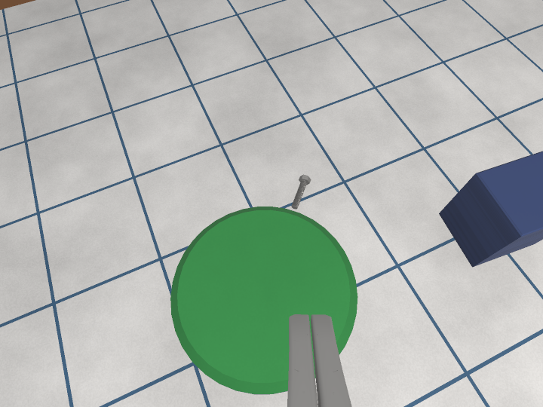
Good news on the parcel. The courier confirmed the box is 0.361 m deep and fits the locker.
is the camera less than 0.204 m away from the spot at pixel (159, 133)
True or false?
false
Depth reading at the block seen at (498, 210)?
around 0.166 m
